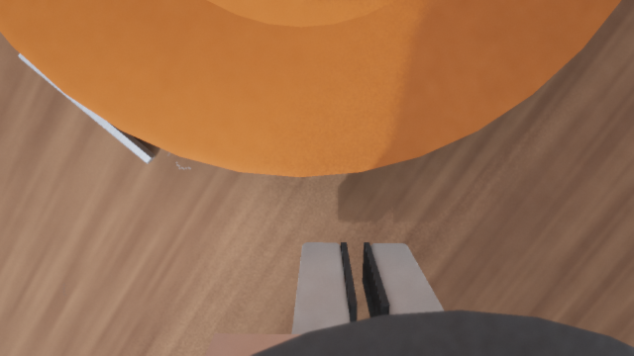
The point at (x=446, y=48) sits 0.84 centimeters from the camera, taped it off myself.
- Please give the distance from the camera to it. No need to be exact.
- That 0.84 centimeters doesn't fit this picture. I'd estimate 11 centimeters.
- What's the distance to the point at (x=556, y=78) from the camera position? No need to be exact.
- 12 centimeters
